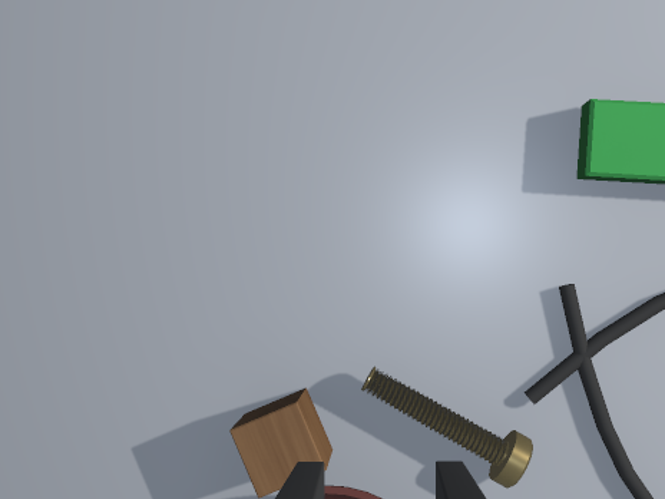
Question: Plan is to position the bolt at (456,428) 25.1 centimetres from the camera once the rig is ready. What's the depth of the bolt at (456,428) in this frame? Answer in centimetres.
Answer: Maybe 28.2 cm.

